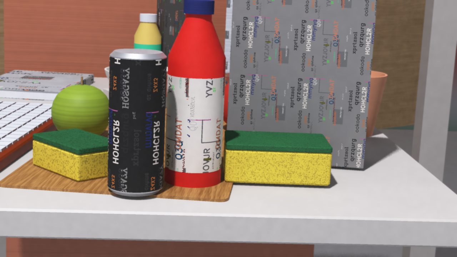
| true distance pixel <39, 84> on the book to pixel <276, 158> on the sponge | 62 cm. |
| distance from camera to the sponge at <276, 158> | 81 cm. |
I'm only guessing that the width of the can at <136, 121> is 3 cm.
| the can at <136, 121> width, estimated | 5 cm. |
